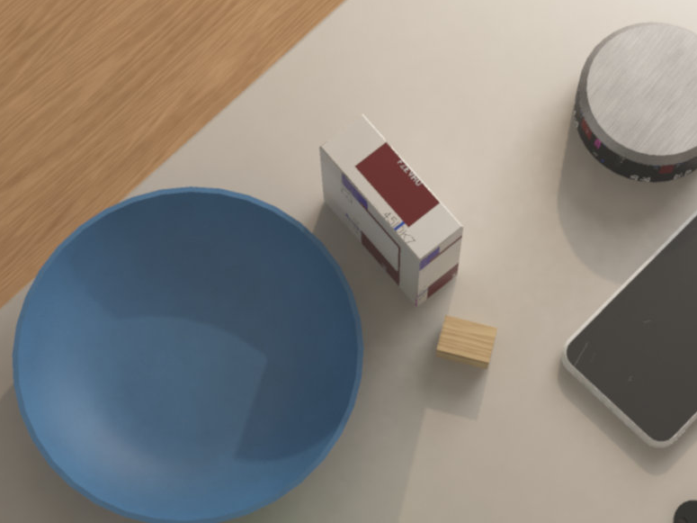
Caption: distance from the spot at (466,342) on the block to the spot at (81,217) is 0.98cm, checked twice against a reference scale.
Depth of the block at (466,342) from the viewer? About 98.5cm
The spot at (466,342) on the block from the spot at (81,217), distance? About 82.5cm, going by the photo. Is 0.98cm a typo?
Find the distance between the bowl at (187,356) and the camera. About 99.6cm
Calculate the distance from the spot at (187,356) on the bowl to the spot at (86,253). About 7.7cm
